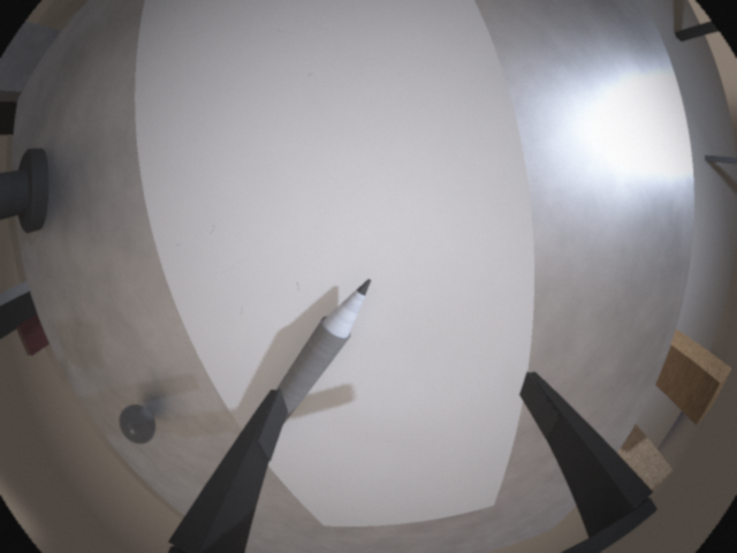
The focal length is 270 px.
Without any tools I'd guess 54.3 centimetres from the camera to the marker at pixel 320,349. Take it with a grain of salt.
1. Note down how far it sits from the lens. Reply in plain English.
The distance between the lens and the marker at pixel 320,349 is 12.1 centimetres.
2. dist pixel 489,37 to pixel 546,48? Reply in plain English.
The Euclidean distance from pixel 489,37 to pixel 546,48 measures 3.7 centimetres.
